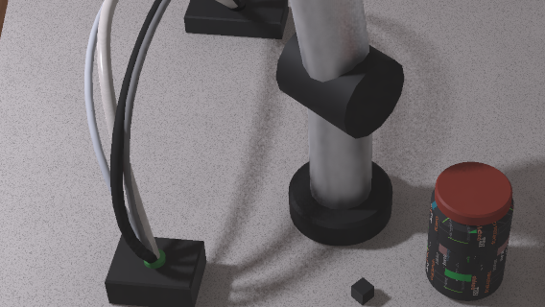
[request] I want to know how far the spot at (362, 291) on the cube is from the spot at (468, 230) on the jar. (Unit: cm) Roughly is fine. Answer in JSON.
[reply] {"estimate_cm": 14}
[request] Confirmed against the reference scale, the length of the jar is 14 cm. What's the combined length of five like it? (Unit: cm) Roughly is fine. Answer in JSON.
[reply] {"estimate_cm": 70}
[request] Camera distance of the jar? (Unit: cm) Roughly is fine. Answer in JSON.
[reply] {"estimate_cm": 99}
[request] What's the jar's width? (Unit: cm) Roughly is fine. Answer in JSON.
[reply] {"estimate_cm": 8}
